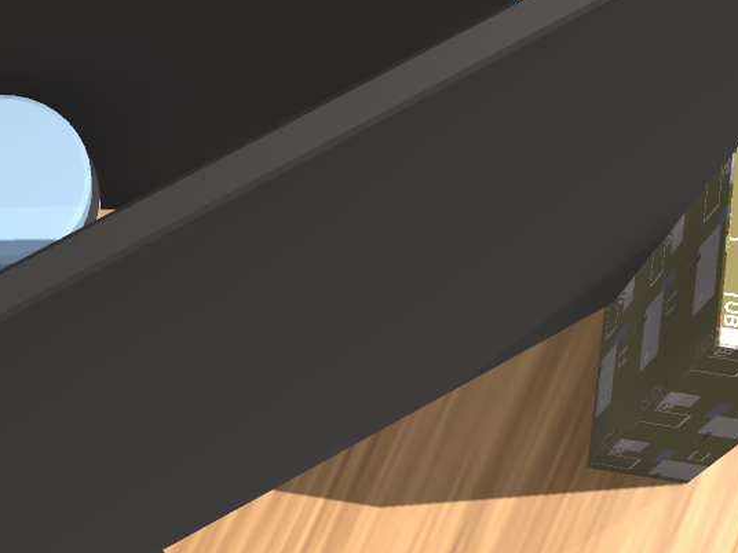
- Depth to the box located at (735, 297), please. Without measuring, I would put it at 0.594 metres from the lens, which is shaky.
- 0.621 metres.
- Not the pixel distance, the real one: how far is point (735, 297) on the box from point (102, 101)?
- 0.213 metres.
